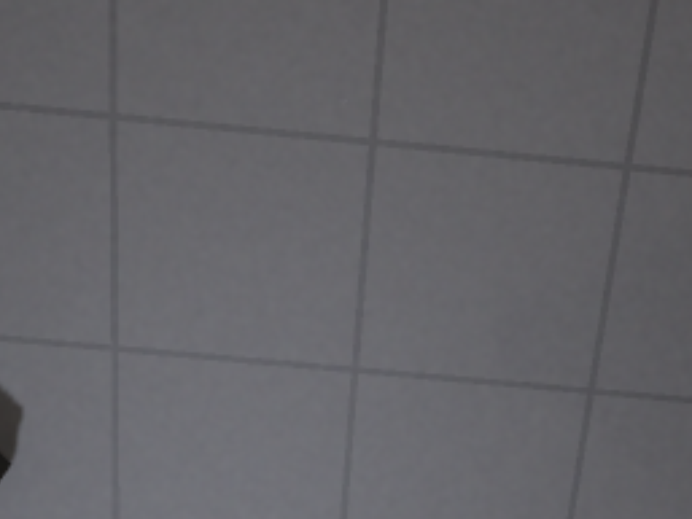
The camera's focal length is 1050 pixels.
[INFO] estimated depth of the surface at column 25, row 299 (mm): 257
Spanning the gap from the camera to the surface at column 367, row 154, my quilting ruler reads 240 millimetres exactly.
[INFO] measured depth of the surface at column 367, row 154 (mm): 240
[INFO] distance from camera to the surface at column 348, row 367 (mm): 261
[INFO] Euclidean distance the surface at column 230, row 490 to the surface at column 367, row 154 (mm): 97
